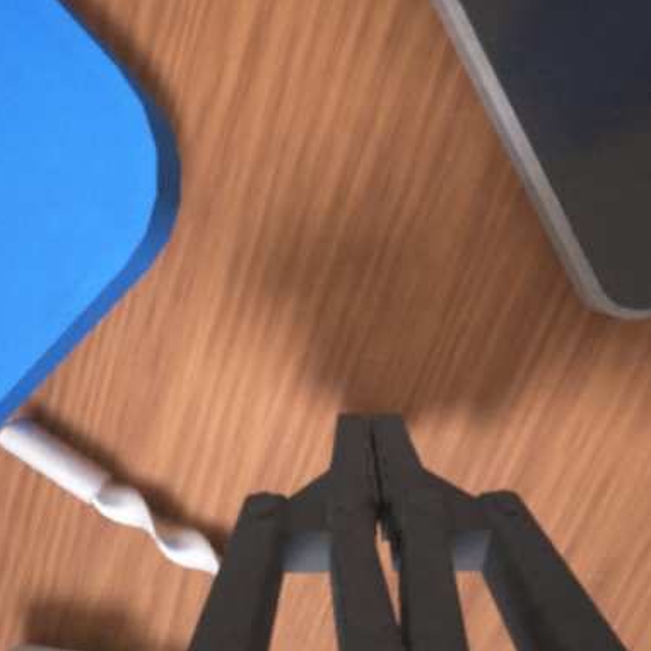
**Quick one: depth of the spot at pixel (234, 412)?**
10.4 cm

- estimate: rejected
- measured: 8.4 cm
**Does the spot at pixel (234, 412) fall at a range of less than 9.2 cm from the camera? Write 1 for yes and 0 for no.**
1

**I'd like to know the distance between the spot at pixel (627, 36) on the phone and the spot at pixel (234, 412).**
9.9 cm

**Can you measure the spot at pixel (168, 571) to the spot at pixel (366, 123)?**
11.2 cm

